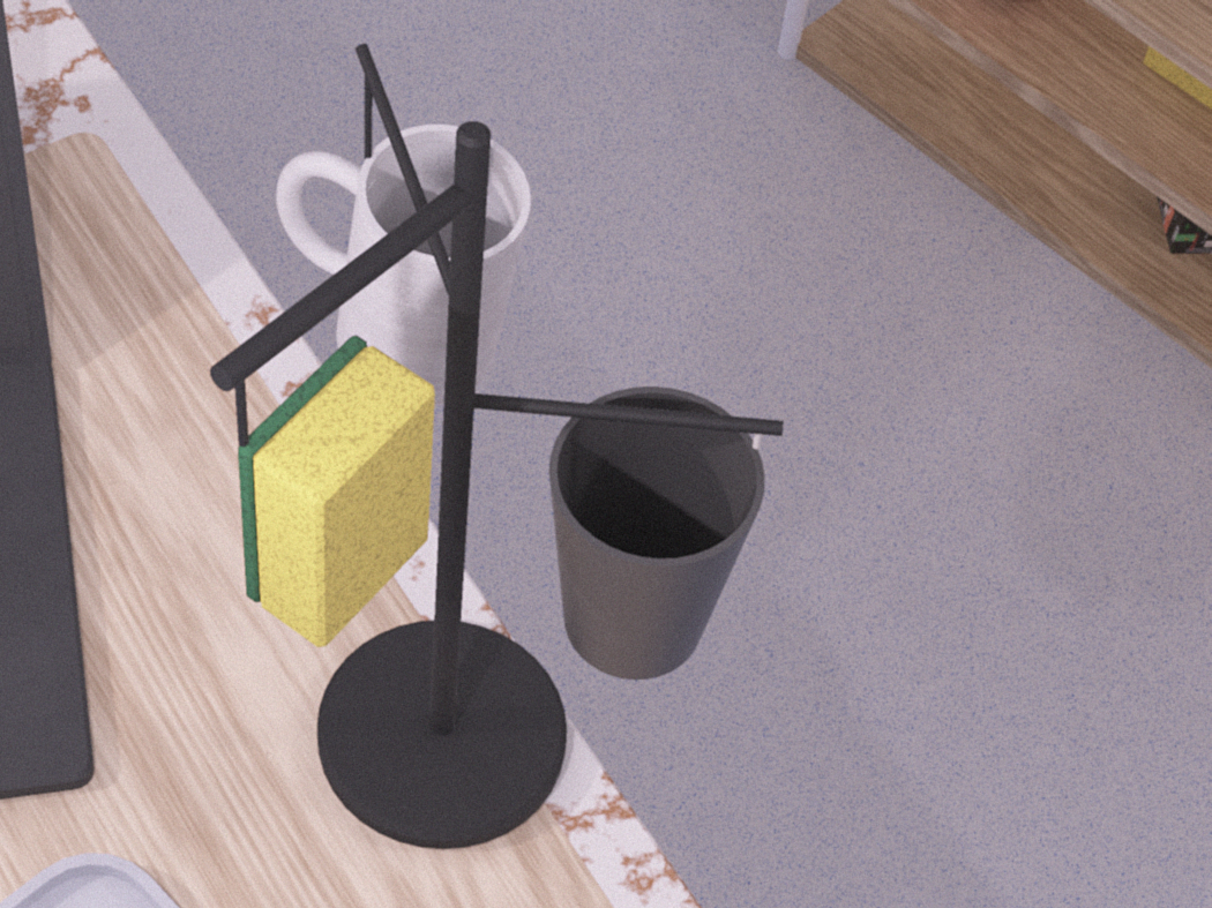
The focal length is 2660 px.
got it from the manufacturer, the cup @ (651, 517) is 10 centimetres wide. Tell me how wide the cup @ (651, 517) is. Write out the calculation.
Actual span = 10.0 cm (given)
There's nothing to calculate: the width is 10.0 cm.
